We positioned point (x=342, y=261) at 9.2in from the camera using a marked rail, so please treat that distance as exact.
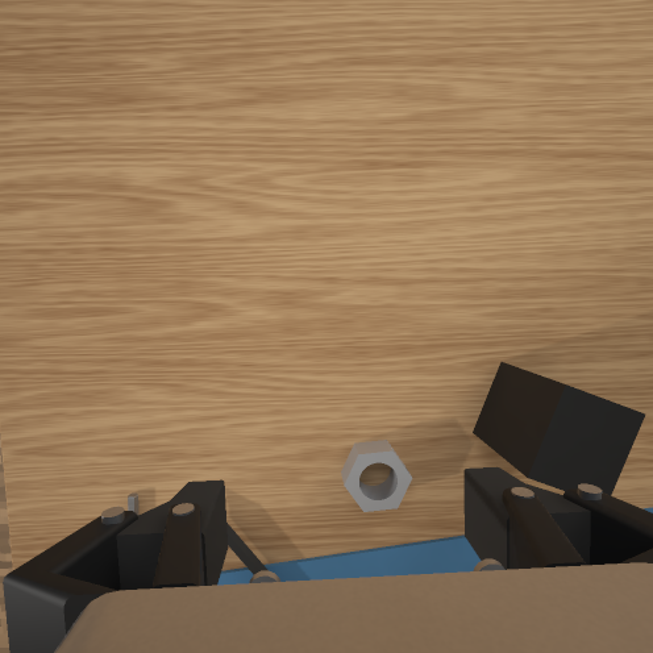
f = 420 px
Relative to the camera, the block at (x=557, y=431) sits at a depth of 7.4in.
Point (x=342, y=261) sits 9.2in from the camera.
